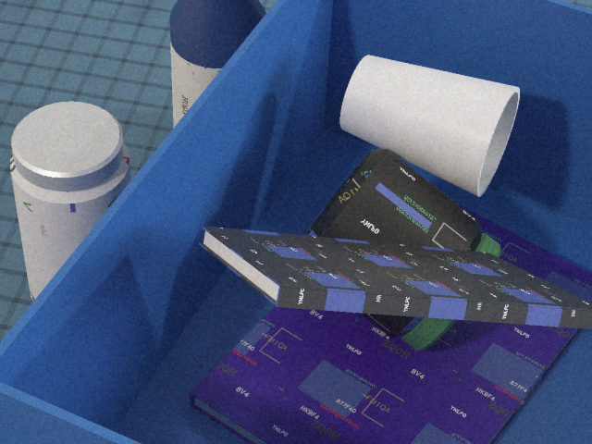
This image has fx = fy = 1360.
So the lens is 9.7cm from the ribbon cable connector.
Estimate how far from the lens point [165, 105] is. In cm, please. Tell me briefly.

100.5 centimetres from the camera.

